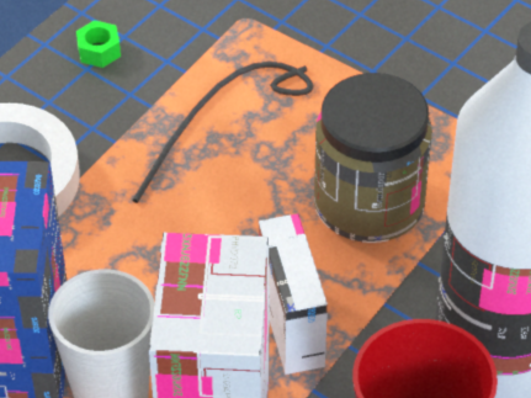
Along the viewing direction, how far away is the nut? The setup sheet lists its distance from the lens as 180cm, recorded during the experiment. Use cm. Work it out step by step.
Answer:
Depth = 180.0 cm (your figure)
So the depth is 180.0 cm.
